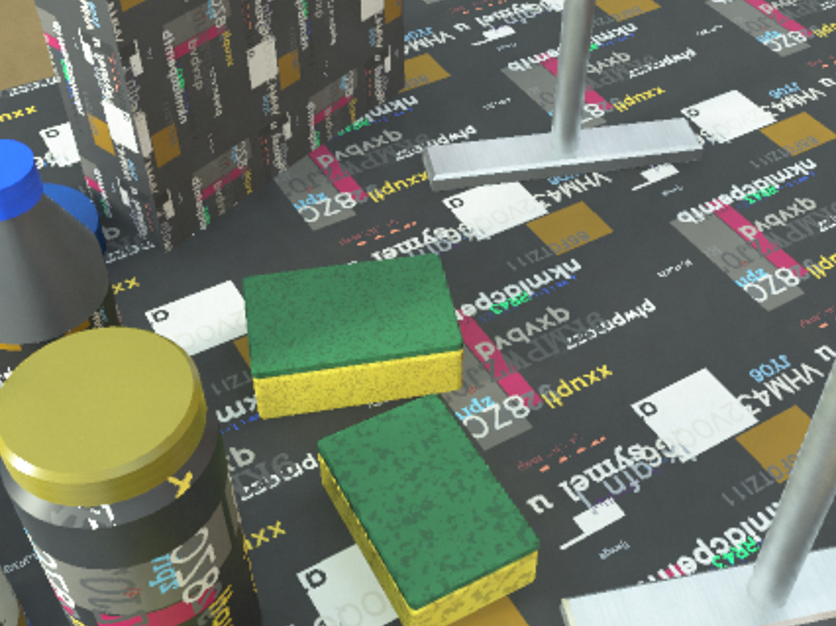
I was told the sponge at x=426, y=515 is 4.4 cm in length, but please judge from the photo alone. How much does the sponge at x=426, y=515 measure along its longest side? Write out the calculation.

Distance from the camera ≈ 44.7 cm
Endpoints: (376, 416), (484, 605)
Span in the image = √((484 - 376)² + (605 - 416)²) = 218 px
Focal length ≈ 1100 px
True span = distance from the camera × span in the image / focal length = 44.7 × 218 / 1100 = 8.9 cm
